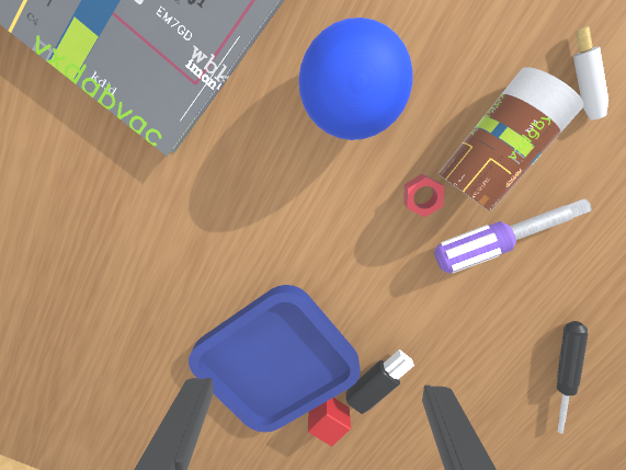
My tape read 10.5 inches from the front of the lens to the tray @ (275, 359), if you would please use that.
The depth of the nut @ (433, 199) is 8.9 inches.
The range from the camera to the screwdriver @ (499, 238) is 8.7 inches.
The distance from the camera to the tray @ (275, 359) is 10.5 inches.
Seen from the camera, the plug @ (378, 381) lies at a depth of 10.1 inches.
